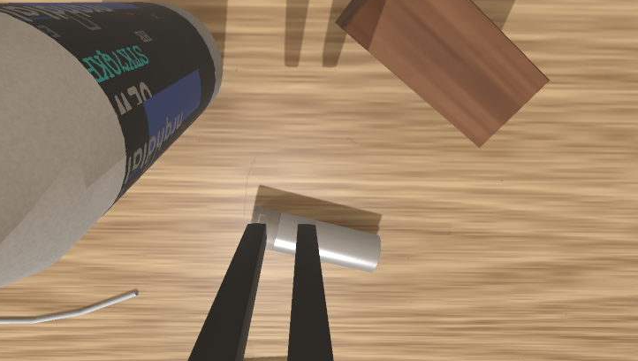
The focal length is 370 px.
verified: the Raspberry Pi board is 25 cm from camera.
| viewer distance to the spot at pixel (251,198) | 20.2 cm |
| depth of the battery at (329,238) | 19.3 cm |
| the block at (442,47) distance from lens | 12.2 cm |
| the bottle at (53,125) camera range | 6.1 cm |
